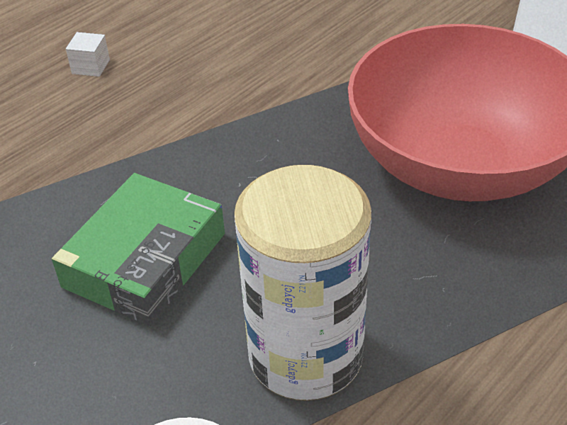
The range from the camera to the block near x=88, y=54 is 68.9 centimetres.
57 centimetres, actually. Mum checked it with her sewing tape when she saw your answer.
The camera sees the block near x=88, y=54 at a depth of 57 centimetres.
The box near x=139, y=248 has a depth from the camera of 43.4 centimetres.
